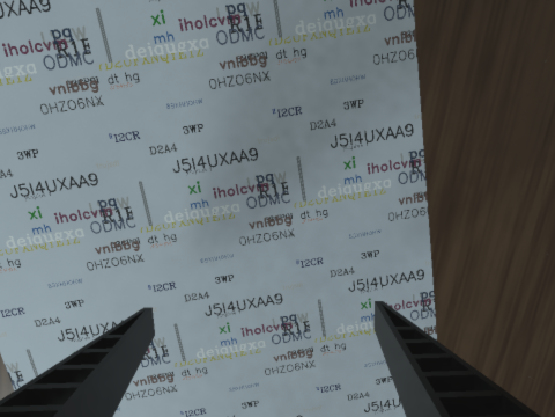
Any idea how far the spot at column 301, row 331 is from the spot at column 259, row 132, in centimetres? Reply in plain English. Straight line: 9.9 cm.
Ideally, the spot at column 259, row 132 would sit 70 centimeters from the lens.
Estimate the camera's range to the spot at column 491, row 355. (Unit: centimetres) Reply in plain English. 20.6 cm from the camera.
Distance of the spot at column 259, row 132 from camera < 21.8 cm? yes
